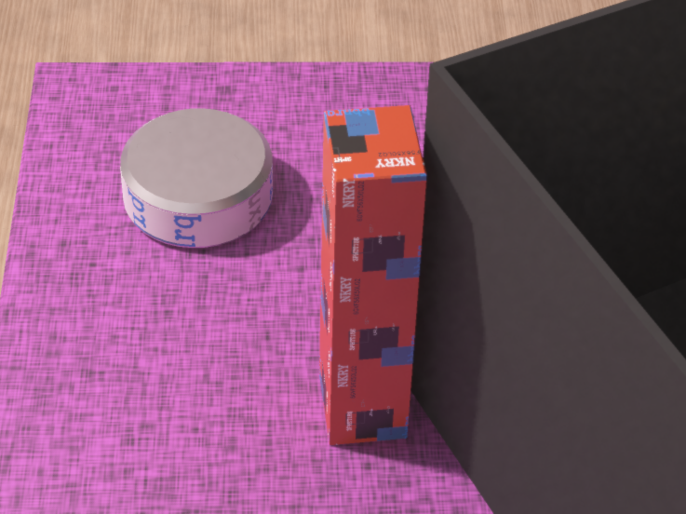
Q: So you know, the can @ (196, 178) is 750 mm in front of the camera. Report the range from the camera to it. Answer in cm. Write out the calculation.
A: Depth: about 75.0 cm (from the question)
Answer: 75.0 cm
